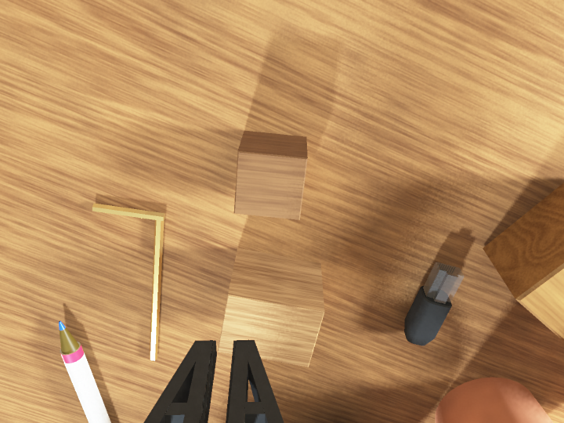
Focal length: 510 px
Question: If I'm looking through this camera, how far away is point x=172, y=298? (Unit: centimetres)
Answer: 24.2 cm.

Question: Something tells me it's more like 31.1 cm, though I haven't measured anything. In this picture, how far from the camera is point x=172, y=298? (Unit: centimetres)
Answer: 24.2 cm.

